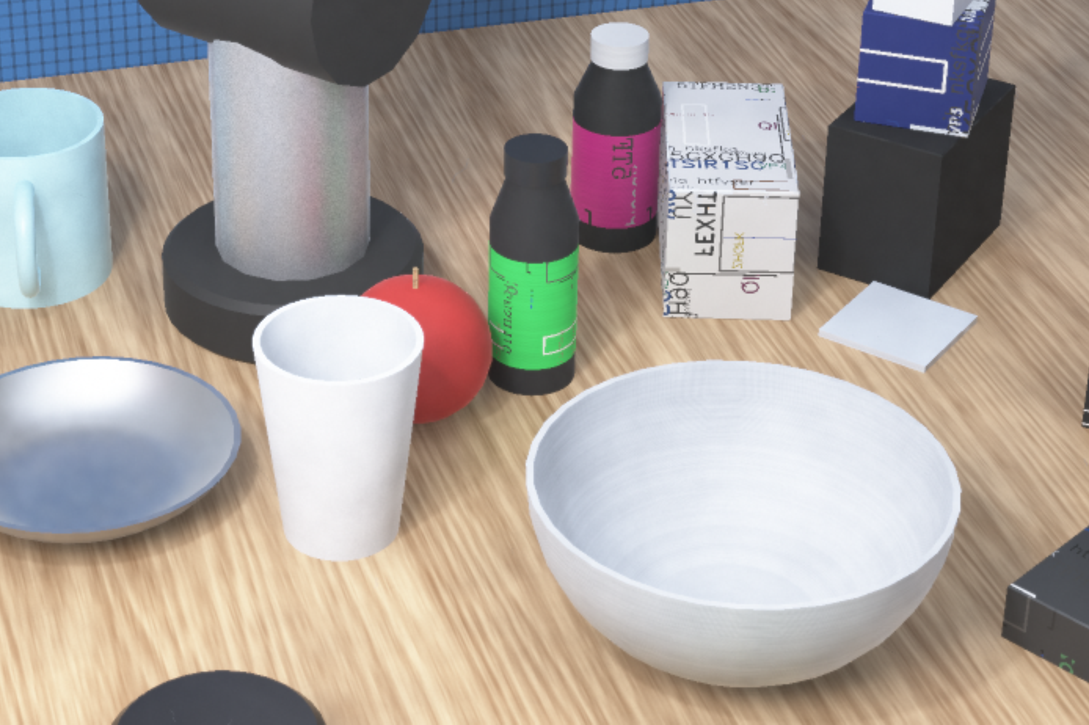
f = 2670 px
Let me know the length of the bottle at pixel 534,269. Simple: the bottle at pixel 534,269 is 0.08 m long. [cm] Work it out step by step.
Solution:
Real size = 8.0 cm (as stated)
Answer: 8.0 cm
